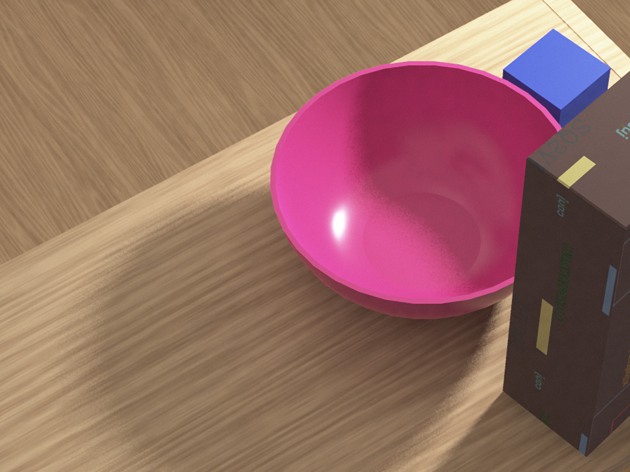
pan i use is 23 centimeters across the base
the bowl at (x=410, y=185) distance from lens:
112 centimeters
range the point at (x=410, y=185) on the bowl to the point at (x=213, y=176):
11.2 centimeters
